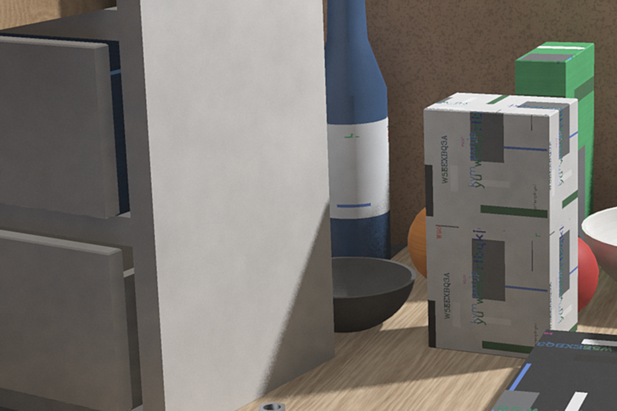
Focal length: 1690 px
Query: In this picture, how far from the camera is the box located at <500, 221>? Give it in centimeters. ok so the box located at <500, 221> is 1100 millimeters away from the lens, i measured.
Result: 110
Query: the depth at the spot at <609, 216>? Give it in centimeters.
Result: 129
